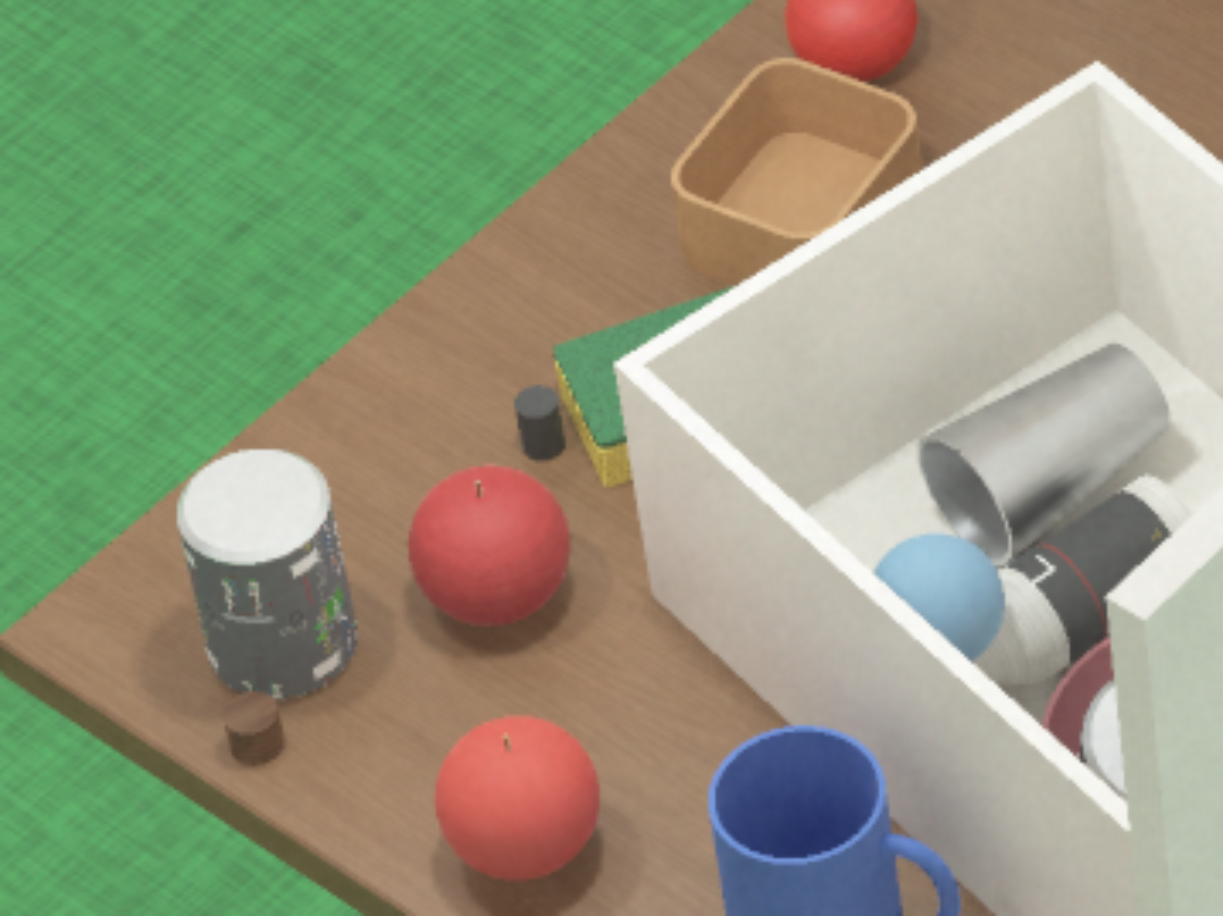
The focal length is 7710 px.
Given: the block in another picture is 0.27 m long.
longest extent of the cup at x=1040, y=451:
0.13 m
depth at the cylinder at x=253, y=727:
3.74 m
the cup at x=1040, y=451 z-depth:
3.79 m
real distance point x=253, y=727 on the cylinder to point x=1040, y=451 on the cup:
0.4 m
